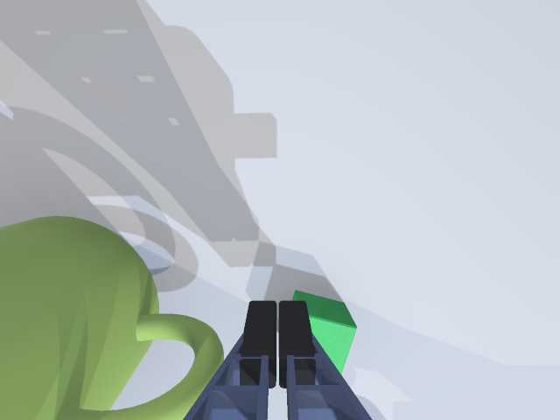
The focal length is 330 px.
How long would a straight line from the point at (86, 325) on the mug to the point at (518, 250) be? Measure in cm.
Approximately 18.2 cm.
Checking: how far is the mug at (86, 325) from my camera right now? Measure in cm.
Approximately 10.2 cm.
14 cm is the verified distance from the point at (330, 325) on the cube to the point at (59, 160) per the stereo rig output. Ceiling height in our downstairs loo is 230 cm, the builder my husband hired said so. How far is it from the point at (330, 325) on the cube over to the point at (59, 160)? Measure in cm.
14 cm.
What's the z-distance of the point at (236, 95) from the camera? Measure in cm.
Approximately 14.8 cm.
